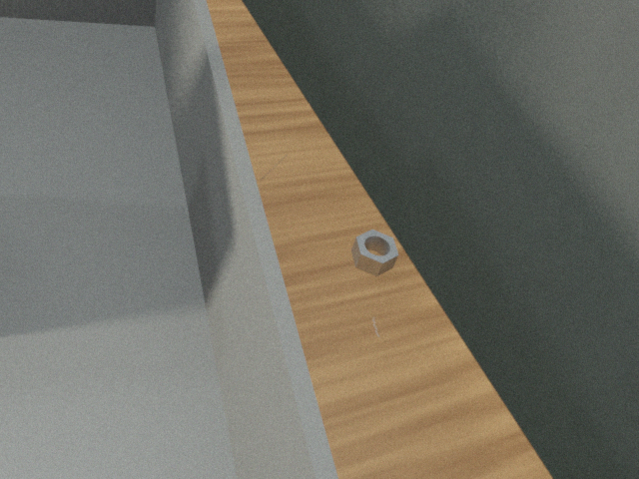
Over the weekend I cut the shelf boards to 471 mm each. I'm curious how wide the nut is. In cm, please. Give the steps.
Distance: about 28.5 cm
Edge pixels: (353, 243), (394, 261)
Size in the image = sqrt((394 - 353)^2 + (261 - 243)^2) = 45 px
Focal length: about 710 px
True size = distance * size in the image / focal length = 28.5 * 45 / 710 = 1.8 cm
